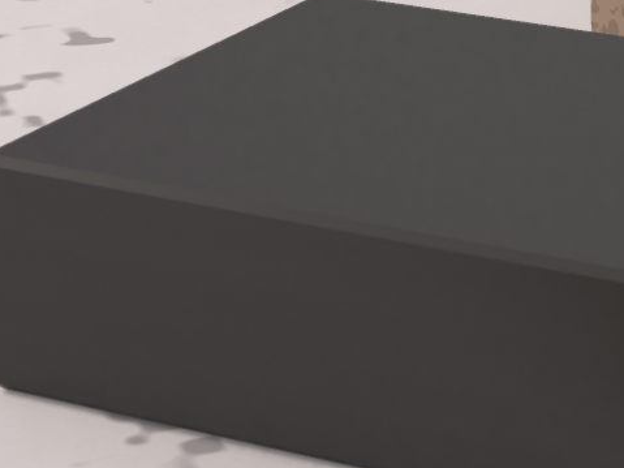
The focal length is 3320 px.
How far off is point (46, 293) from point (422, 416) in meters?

0.039 metres

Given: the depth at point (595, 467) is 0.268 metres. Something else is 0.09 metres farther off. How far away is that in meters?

0.358 metres

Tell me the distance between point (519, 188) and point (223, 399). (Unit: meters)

0.032 metres

